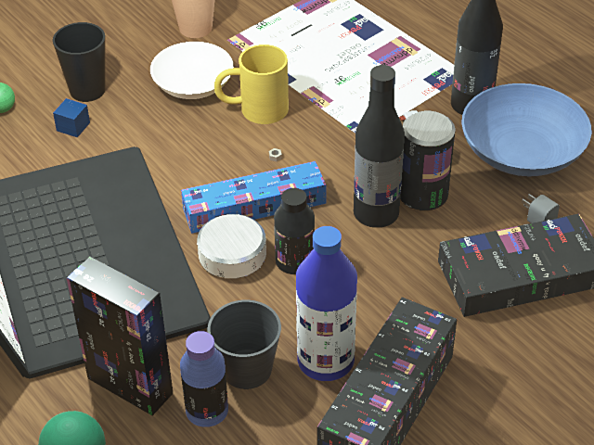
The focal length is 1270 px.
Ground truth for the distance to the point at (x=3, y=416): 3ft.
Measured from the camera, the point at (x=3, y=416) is 3ft away.
